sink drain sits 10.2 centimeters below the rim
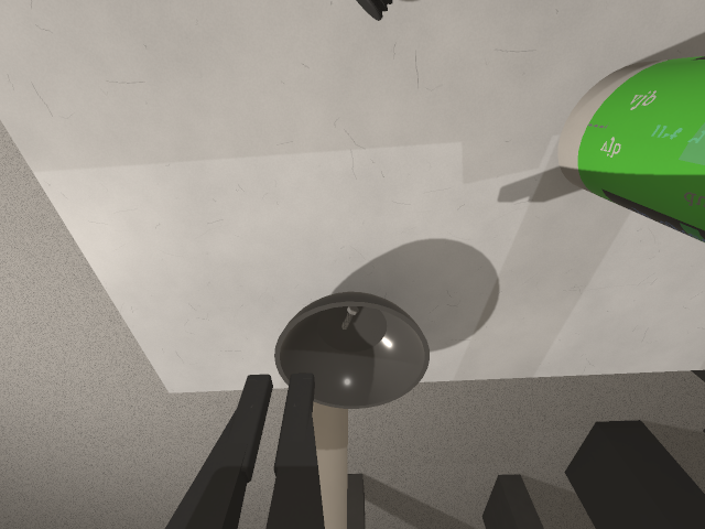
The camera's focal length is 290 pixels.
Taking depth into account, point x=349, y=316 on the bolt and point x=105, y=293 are 165 centimeters apart.
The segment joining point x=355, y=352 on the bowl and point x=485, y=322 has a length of 9.2 centimeters.
